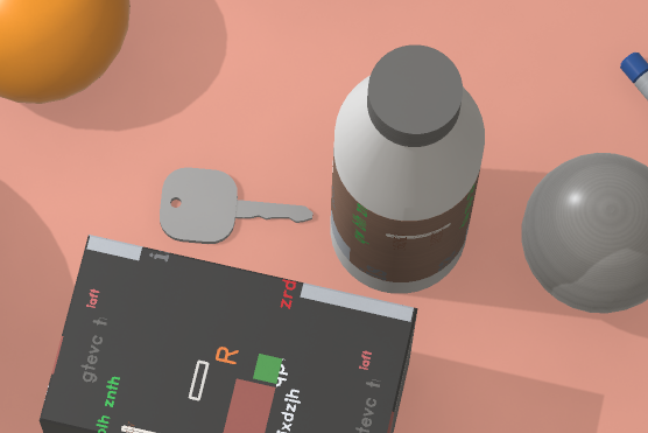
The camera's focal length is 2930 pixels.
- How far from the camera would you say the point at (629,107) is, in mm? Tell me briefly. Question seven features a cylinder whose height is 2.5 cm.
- The range from the camera to the point at (629,107) is 1084 millimetres.
